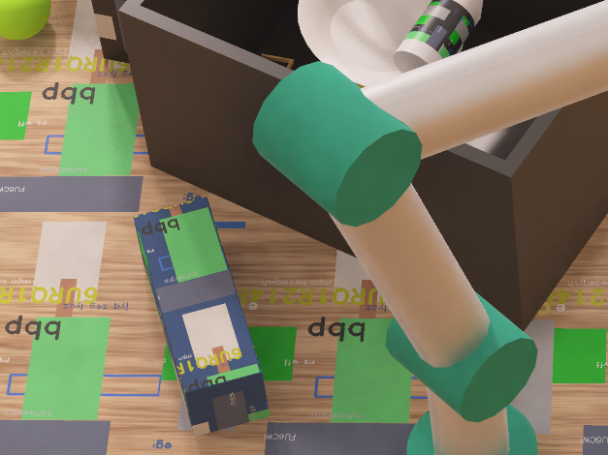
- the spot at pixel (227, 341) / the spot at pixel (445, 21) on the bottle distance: 0.34 meters
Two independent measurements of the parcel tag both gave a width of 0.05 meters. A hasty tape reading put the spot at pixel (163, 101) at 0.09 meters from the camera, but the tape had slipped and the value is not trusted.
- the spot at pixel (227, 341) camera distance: 3.01 meters
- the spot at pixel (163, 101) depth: 3.12 meters
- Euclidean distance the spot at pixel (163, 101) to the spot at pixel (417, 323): 0.49 meters
